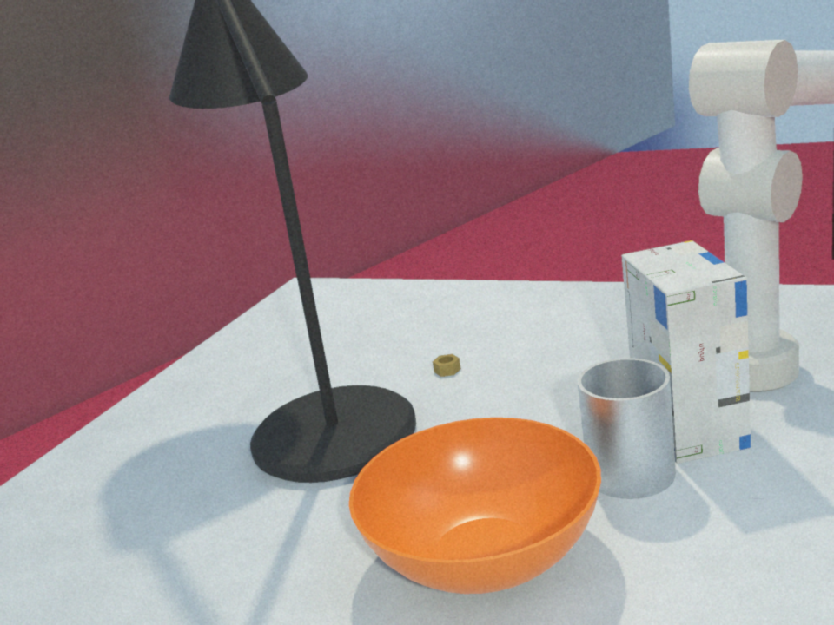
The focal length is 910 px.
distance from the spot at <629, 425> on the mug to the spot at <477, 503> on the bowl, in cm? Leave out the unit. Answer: 13.7
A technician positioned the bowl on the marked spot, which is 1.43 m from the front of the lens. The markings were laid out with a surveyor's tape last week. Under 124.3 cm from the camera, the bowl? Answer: No
